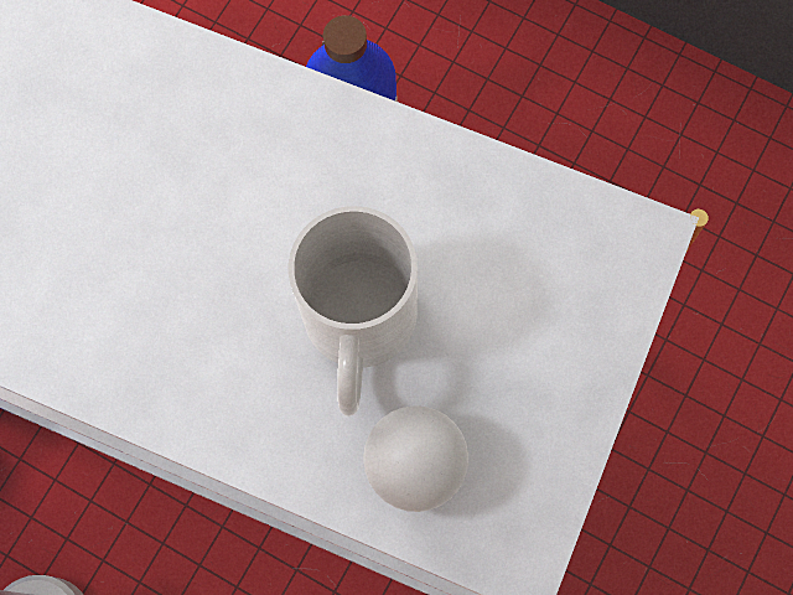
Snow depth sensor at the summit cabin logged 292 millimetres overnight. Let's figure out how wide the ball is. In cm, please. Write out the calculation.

Depth ≈ 64.0 cm
Opposite edges: (363, 458), (467, 458)
Span in pixels = 467 - 363 = 104 px
Focal length ≈ 1210 px
Actual span = depth × span in pixels / focal length = 64.0 × 104 / 1210 = 5.5 cm
